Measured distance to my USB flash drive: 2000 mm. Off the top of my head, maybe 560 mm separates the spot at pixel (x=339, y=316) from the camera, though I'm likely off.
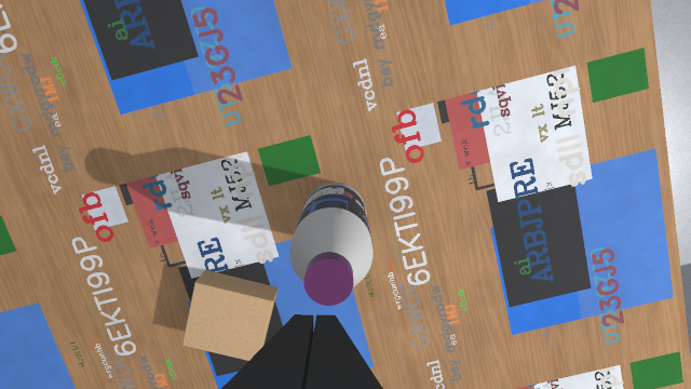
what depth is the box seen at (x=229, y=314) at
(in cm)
It's about 42.7cm away.
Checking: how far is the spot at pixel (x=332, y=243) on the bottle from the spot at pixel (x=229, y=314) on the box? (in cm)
Estimated: 18.6cm.
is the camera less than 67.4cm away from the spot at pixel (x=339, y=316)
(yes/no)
yes
